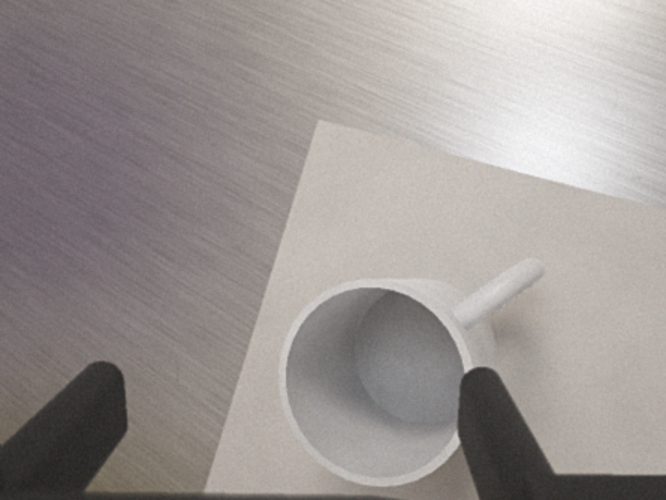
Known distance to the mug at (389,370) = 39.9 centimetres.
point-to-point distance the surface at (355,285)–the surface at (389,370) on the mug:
12.9 centimetres.
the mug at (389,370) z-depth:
39.9 centimetres.
